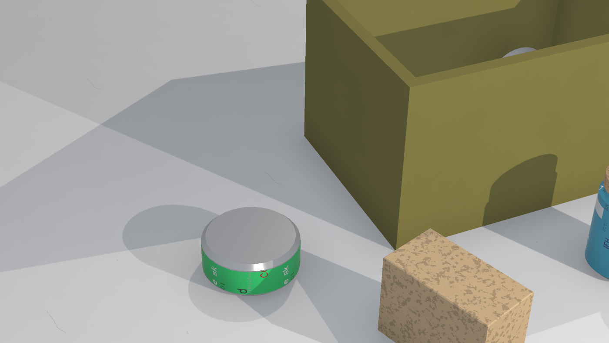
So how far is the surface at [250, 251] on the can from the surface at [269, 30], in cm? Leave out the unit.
45.4
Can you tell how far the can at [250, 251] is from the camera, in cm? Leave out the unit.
86.7
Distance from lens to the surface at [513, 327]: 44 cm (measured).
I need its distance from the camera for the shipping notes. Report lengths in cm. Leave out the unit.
44
